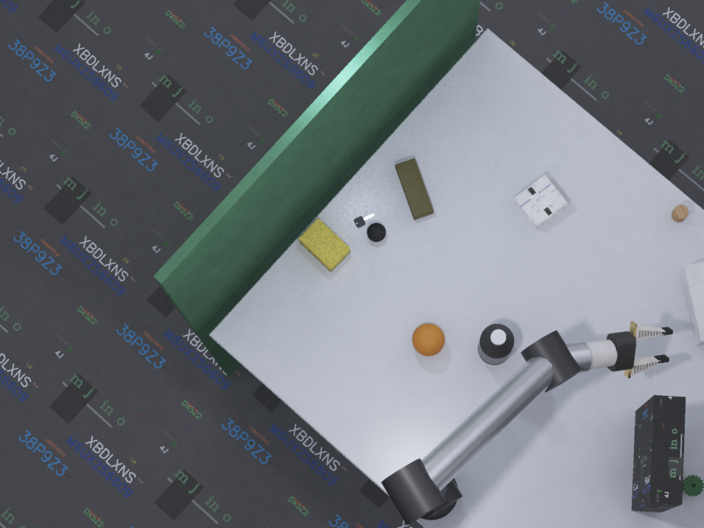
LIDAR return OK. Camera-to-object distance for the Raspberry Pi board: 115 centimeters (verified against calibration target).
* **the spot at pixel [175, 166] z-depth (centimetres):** 493
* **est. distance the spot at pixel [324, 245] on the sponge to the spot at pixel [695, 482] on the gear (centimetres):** 89
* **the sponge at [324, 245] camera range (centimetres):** 396
